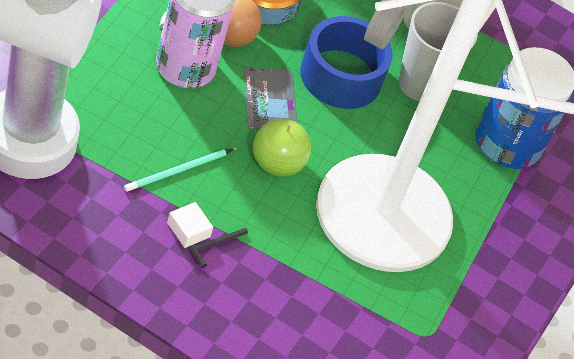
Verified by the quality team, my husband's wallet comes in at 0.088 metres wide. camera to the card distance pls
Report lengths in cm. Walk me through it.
Physical size ≈ 5.4 cm
Edge pixels: (246, 98), (294, 95)
Size in the image = sqrt((294 - 246)^2 + (98 - 95)^2) = 48 px
Focal length ≈ 1650 px
Depth = focal length * physical size / size in the image = 1650 * 5.4 / 48 = 185.6 cm
